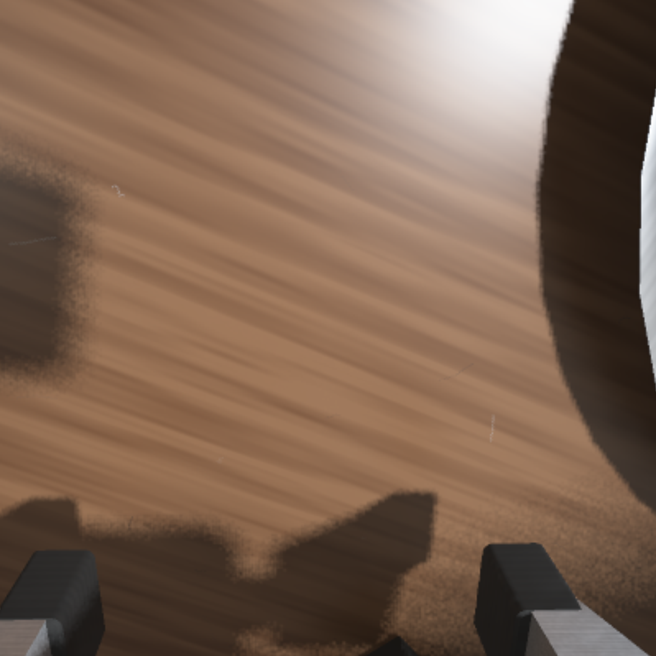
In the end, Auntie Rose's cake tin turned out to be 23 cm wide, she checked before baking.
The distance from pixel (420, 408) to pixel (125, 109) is 8 cm.
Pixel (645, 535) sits 14.2 cm from the camera.
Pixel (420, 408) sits 12.8 cm from the camera.
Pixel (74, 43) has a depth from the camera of 10.3 cm.
